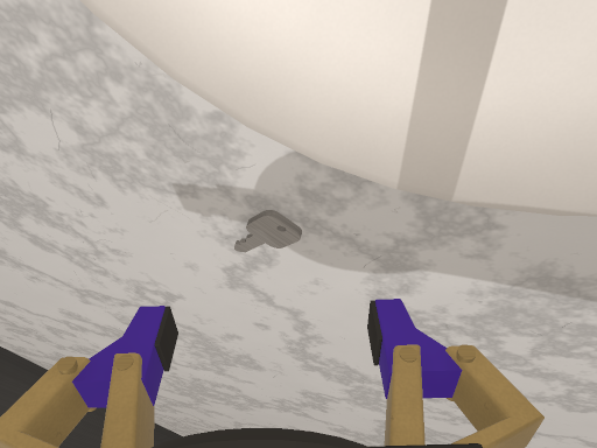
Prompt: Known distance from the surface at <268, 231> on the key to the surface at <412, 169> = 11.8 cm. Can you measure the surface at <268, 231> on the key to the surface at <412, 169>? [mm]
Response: 118 millimeters

